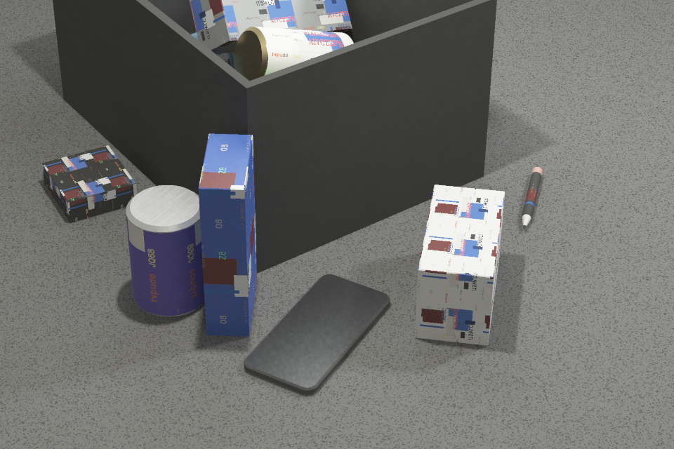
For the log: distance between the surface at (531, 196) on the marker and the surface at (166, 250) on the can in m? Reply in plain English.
It's about 0.42 m.
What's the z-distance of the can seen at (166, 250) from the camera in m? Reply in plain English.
Maybe 1.51 m.
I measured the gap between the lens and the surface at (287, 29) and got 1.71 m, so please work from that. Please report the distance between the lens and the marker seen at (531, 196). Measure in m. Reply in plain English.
That's 1.7 m.
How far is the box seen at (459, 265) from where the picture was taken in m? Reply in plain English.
1.49 m.
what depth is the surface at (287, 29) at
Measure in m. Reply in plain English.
It's 1.71 m.
